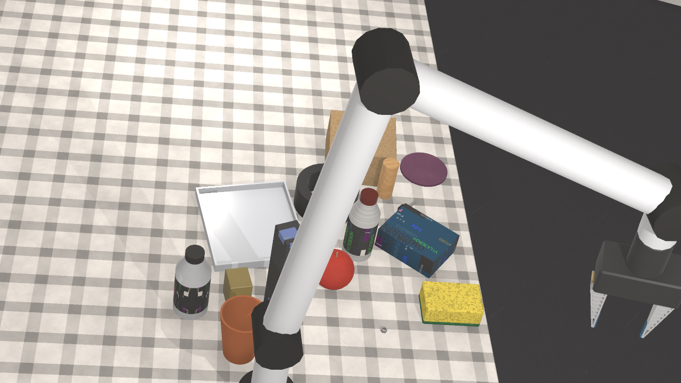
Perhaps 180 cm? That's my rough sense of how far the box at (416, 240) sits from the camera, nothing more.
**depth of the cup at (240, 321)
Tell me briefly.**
I'd estimate 177 cm.

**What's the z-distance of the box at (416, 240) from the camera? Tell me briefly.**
It's roughly 195 cm from the lens.

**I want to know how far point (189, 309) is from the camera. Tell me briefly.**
179 cm or so.

